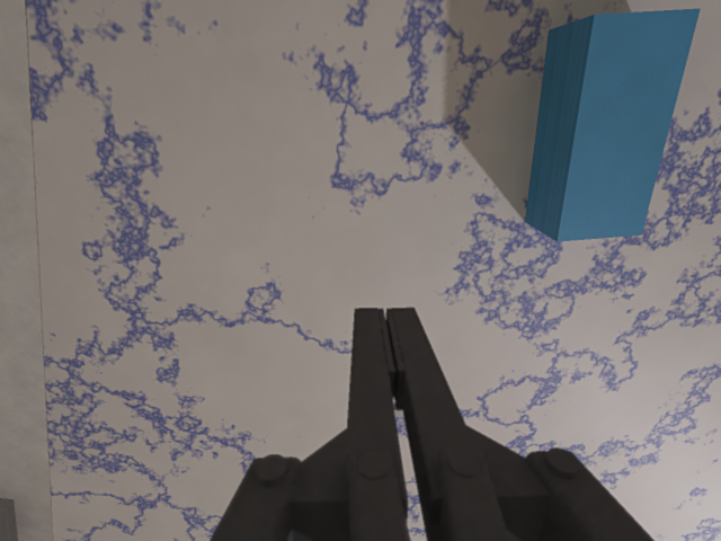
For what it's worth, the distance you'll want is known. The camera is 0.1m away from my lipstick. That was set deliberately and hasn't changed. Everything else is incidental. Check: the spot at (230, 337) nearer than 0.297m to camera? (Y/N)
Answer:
Y
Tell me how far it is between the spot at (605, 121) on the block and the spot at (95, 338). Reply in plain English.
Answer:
Straight-line distance, the spot at (605, 121) on the block to the spot at (95, 338): 0.302m.
